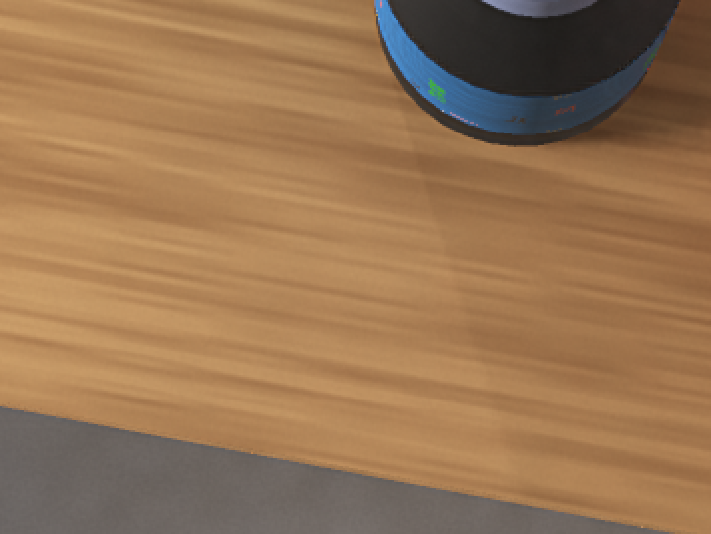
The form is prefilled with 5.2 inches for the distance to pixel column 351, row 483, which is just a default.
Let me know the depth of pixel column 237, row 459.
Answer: 30.5 inches
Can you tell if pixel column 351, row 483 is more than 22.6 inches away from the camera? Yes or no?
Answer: yes
